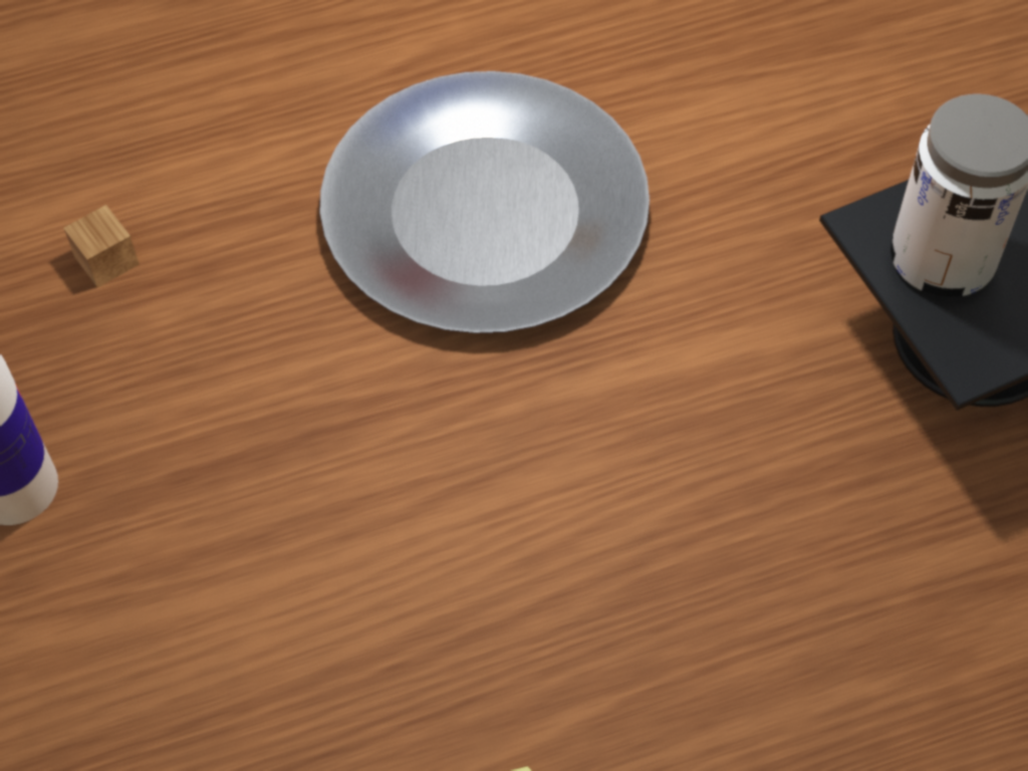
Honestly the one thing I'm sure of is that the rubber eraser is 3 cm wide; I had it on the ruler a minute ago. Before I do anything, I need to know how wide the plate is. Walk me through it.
Distance ≈ 132.0 cm
Edges: (320, 201), (649, 201)
Apparent span = 649 - 320 = 329 px
Focal length ≈ 1760 px
Real span = distance * apparent span / focal length = 132.0 * 329 / 1760 = 24.7 cm
